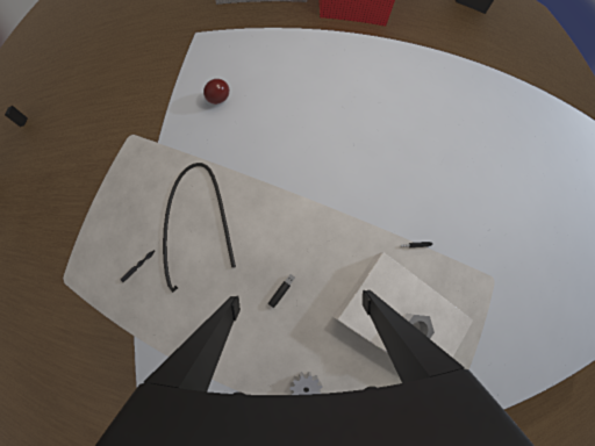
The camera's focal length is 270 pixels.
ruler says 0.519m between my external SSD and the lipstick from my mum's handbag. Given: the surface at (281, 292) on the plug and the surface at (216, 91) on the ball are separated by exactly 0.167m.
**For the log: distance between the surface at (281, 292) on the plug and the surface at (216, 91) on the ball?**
The stated value is 0.167m.

